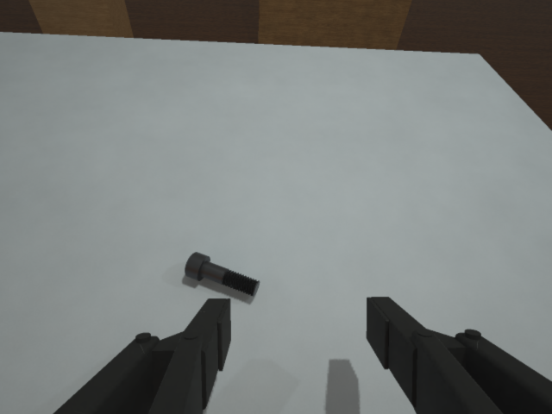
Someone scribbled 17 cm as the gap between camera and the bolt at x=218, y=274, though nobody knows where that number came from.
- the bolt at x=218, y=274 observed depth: 19.3 cm
